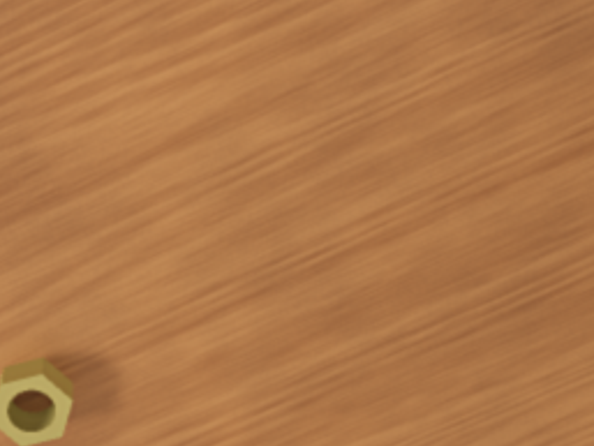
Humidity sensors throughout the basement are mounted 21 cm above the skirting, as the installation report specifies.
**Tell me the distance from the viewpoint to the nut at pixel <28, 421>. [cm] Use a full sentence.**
The camera depth at the nut at pixel <28, 421> is 21.9 cm.

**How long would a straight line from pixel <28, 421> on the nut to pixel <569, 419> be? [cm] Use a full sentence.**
The 3D distance between pixel <28, 421> on the nut and pixel <569, 419> comes to 15.6 cm.

